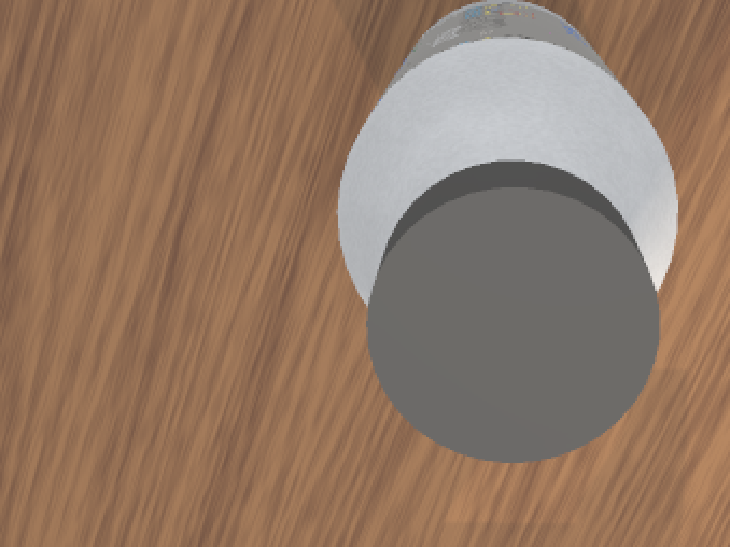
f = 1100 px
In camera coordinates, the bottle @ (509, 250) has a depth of 4 in.
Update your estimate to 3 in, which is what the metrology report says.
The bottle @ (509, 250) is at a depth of 3 in.
